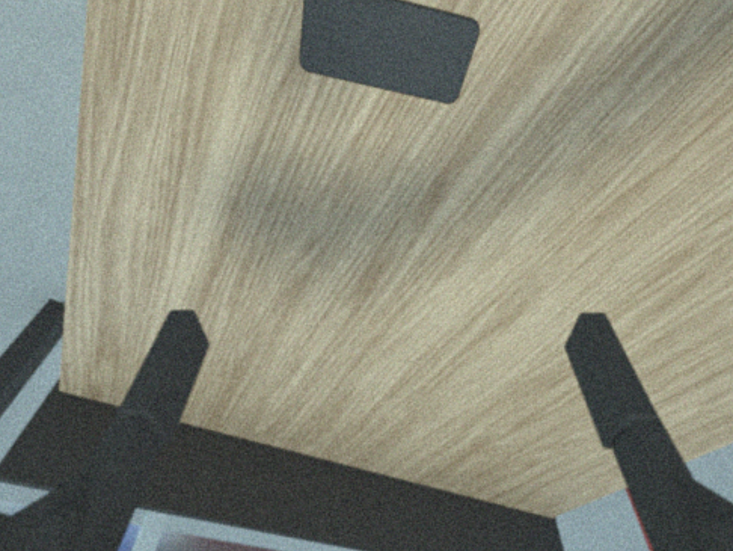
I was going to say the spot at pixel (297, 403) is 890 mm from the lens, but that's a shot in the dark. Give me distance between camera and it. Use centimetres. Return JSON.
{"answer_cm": 73.6}
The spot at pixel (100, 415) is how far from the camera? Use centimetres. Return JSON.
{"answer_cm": 74.3}
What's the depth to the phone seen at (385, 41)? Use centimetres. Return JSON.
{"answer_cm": 33.7}
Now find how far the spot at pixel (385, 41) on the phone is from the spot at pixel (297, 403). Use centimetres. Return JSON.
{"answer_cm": 59}
